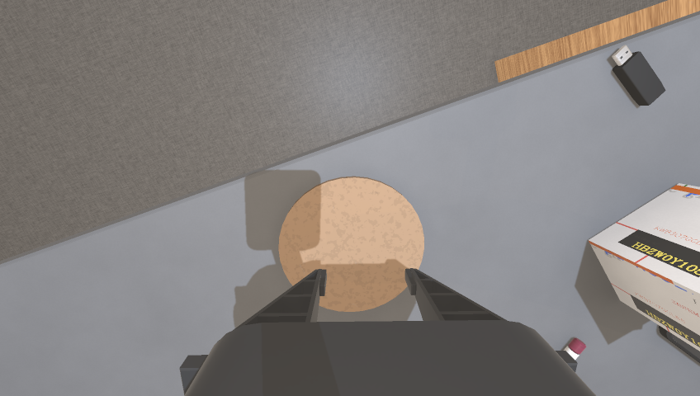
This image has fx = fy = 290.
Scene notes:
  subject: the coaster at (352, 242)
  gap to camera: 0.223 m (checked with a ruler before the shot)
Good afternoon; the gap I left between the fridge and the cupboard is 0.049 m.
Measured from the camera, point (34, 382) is 0.246 m away.
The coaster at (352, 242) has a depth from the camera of 0.223 m.
